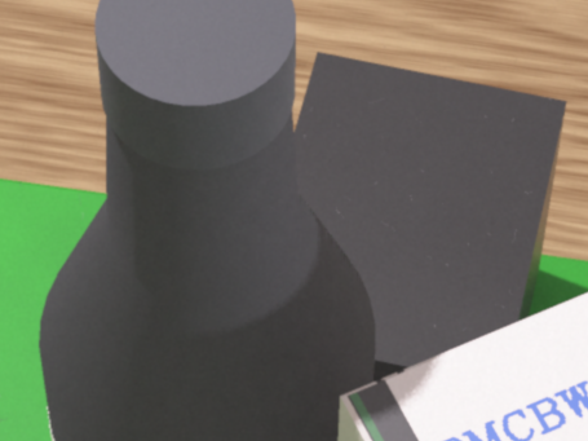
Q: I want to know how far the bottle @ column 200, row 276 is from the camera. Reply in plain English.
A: Along the camera's viewing axis, the bottle @ column 200, row 276 is 0.43 metres out.
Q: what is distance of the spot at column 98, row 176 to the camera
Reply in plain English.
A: The depth at the spot at column 98, row 176 is 1.619 metres.
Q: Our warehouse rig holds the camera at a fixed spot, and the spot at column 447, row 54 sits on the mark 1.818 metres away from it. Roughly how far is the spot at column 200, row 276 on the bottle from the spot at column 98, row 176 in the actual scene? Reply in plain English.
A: The vector from the spot at column 200, row 276 on the bottle to the spot at column 98, row 176 has a length of 1.3 metres.
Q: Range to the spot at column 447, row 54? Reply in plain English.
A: The distance from the camera to the spot at column 447, row 54 is 1.818 metres.
